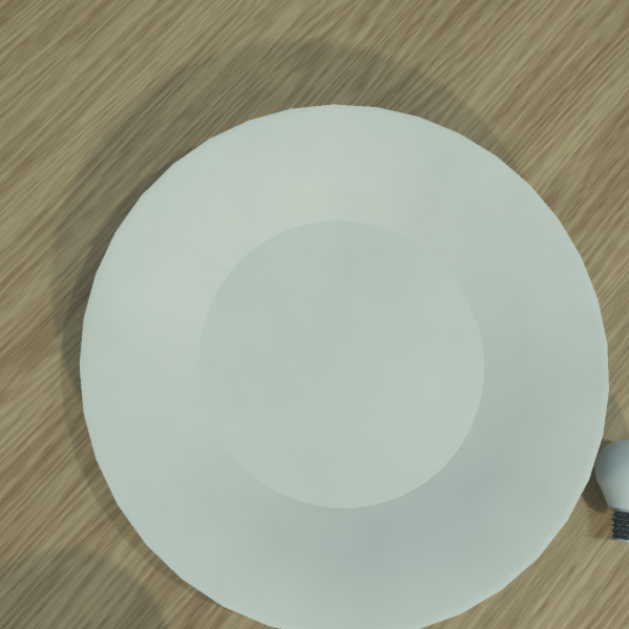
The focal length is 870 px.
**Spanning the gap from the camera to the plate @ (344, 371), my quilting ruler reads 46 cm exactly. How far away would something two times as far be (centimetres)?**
It works out to 92 cm.

